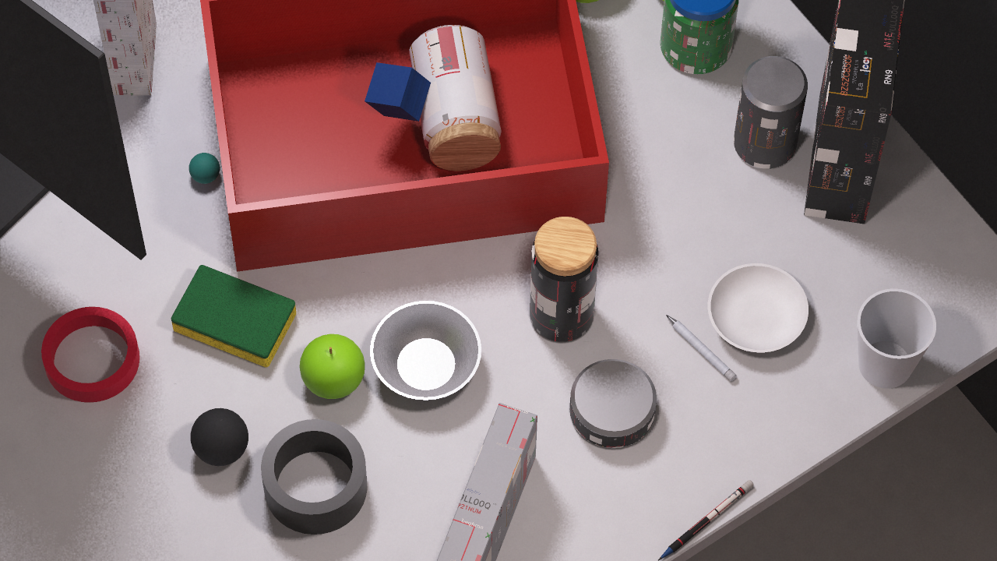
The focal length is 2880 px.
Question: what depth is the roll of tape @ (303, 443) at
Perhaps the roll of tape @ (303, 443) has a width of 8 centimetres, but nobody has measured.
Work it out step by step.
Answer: Real span ≈ 9.9 cm
Edge pixels: (263, 484), (365, 468)
Apparent span = √((365 − 263)² + (484 − 468)²) = 103 px
Depth = focal length × real span ÷ apparent span = 2880 × 9.9 ÷ 103 = 276.8 cm
